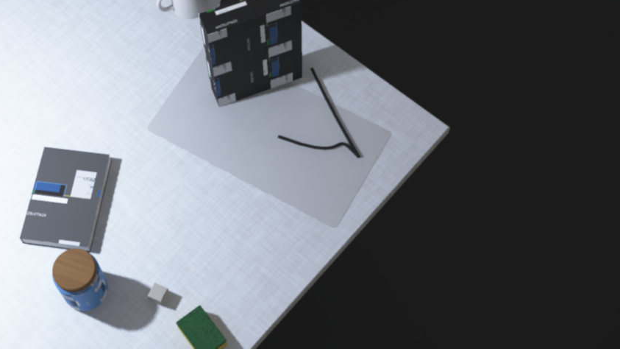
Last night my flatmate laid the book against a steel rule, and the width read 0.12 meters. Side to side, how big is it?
0.12 meters
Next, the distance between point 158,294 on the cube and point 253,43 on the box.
Roughly 0.44 meters
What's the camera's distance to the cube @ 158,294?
Roughly 1.71 meters
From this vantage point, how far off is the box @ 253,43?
Roughly 1.75 meters
